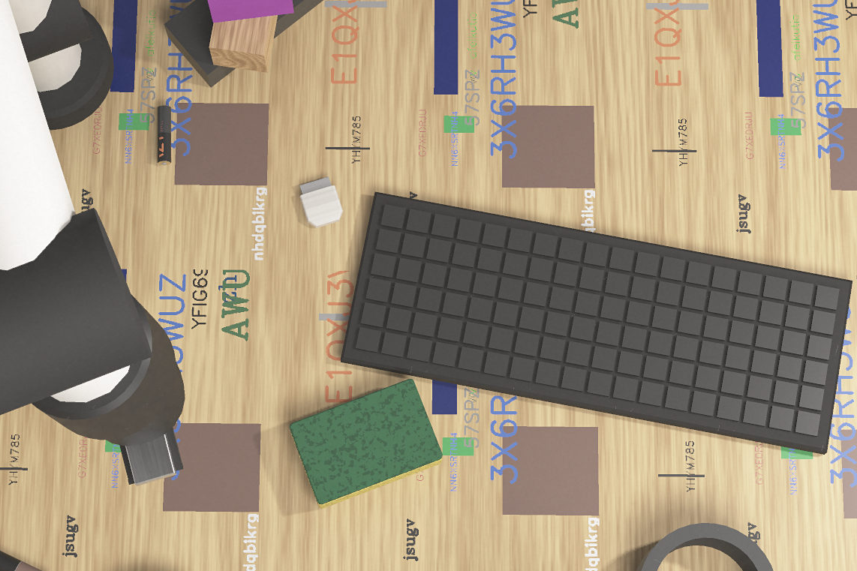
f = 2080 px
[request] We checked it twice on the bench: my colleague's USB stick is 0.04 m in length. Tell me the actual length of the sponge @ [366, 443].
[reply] Approx. 0.1 m.
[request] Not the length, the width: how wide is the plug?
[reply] Approx. 0.03 m.
